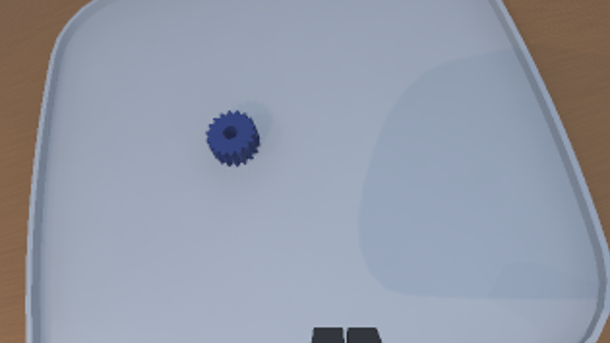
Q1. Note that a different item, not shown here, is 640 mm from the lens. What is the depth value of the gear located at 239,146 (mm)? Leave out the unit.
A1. 204

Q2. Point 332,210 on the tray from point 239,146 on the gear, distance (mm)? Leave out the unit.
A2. 50

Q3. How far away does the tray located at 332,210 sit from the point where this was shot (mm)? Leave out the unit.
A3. 201

